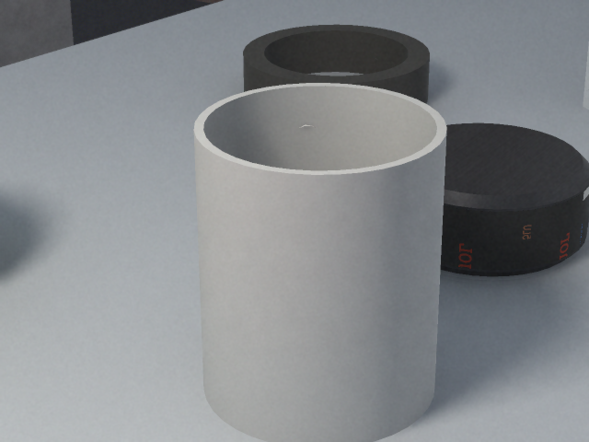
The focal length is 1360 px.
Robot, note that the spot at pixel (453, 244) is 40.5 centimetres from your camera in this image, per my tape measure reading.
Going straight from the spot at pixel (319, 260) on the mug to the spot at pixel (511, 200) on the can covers 10.9 centimetres.
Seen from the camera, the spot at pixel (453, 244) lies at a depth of 40.5 centimetres.
